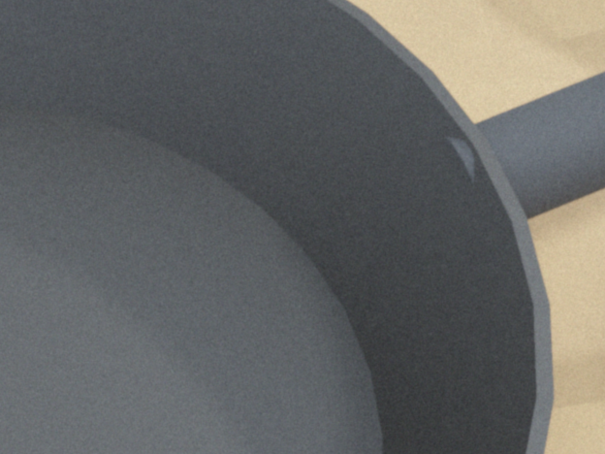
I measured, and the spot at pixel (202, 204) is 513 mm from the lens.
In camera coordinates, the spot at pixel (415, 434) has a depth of 454 mm.
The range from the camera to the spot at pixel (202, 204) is 513 mm.
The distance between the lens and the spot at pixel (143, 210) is 511 mm.
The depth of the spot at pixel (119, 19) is 521 mm.
